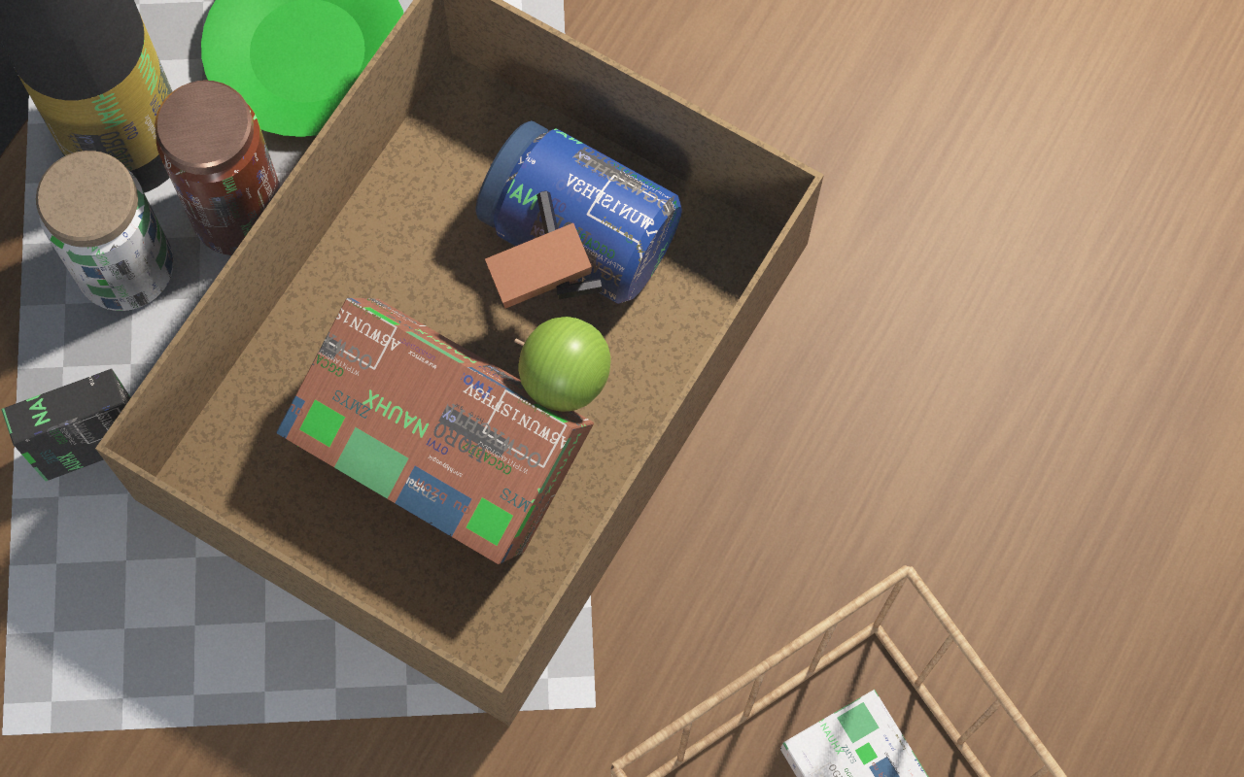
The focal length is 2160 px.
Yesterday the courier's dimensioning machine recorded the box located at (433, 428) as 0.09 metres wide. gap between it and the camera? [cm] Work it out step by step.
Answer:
Physical size ≈ 9.0 cm, as given
Opposite edges: (391, 500), (475, 355)
Size in the image = √((475 − 391)² + (500 − 355)²) = 168 px
Distance from the camera = focal length × physical size / size in the image = 2160 × 9.0 / 168 = 115.7 cm
